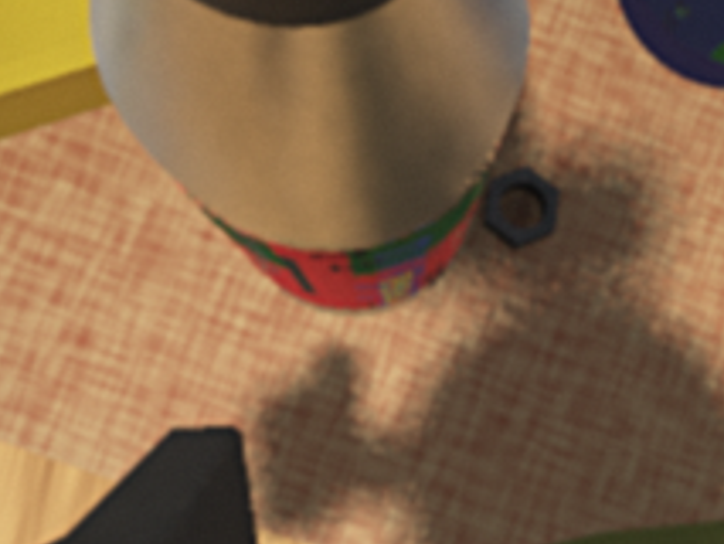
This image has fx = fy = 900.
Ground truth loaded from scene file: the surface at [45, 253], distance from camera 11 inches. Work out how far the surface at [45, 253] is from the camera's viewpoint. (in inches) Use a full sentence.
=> Along the camera's viewing axis, the surface at [45, 253] is 11 inches out.
